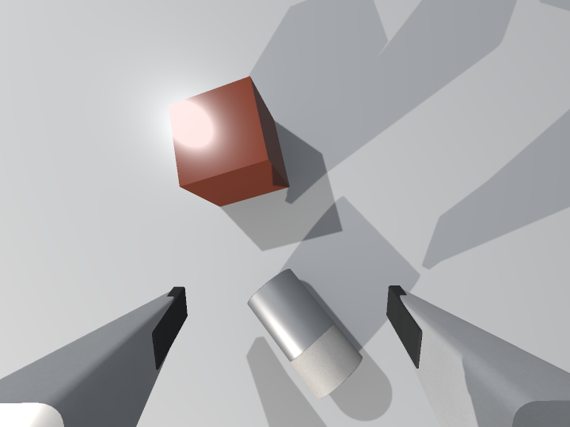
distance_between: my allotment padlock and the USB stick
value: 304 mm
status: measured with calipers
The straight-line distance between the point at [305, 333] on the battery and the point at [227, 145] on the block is 86 mm.
